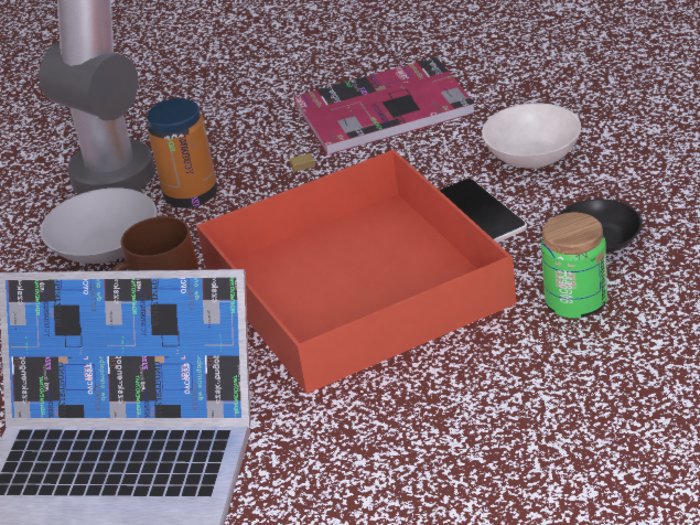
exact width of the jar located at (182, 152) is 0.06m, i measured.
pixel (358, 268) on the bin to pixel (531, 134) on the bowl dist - 0.3m
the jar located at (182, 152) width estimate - 0.06m
